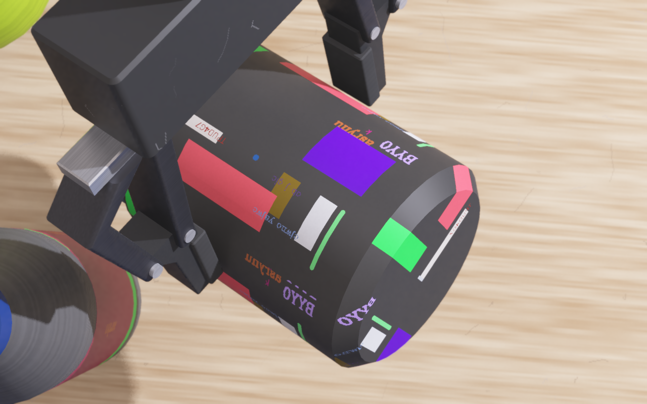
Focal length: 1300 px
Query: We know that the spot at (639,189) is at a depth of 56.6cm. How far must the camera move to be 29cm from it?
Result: It works out to 27.6cm.
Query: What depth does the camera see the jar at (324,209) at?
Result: 40.6cm.
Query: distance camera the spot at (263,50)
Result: 45.6cm.
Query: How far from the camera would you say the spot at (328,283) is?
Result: The camera is 40.4cm from the spot at (328,283).
